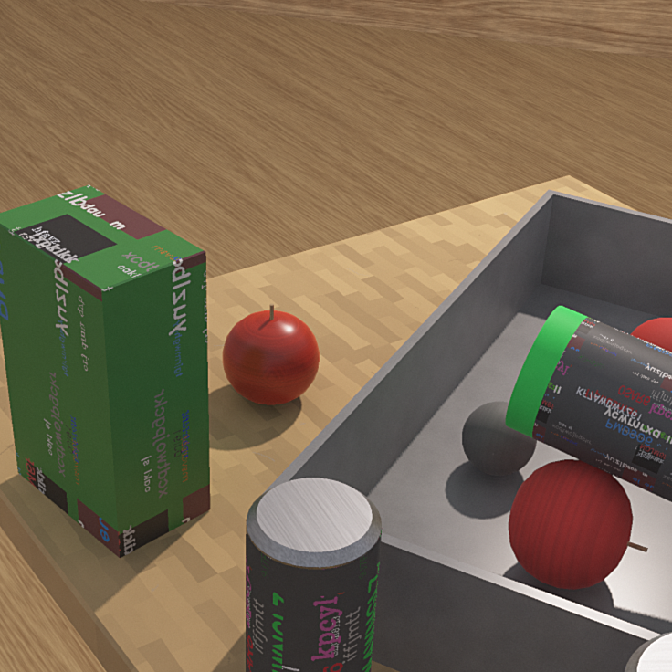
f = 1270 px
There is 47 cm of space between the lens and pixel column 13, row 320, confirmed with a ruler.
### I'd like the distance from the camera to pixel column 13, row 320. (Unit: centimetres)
47 cm

